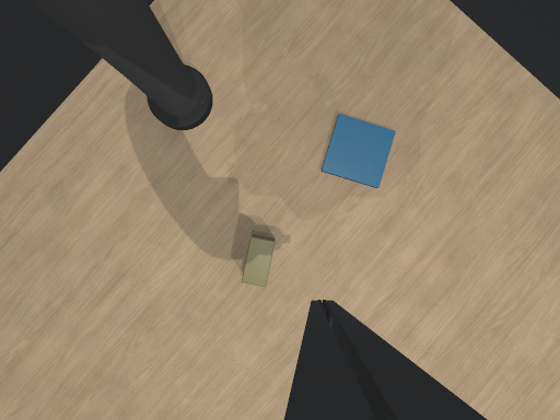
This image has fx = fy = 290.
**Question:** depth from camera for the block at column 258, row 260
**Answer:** 39.5 cm

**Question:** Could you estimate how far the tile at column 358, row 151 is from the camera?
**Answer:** 43.4 cm

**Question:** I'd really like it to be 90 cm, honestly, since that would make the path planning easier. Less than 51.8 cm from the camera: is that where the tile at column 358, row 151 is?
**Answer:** yes

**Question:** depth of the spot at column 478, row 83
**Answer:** 44.6 cm

